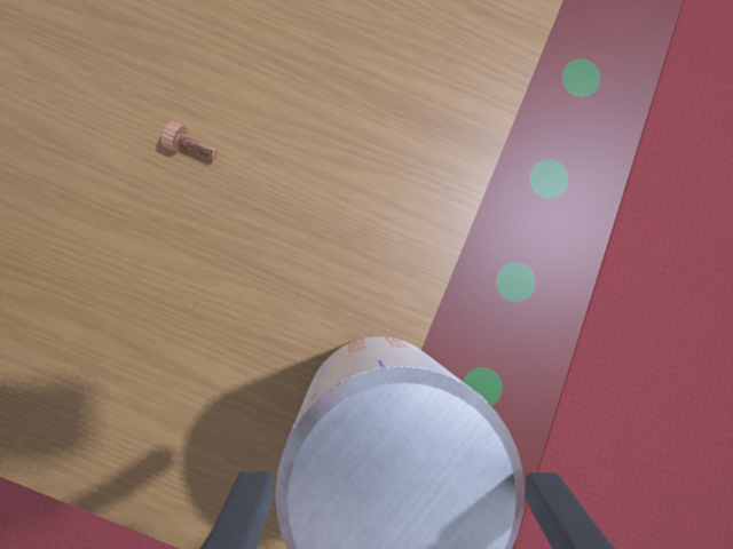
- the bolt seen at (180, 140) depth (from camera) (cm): 23.9
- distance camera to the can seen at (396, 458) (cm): 13.7
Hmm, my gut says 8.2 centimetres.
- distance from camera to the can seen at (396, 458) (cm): 13.7
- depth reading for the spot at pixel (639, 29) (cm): 26.1
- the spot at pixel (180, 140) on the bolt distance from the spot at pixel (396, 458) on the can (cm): 18.8
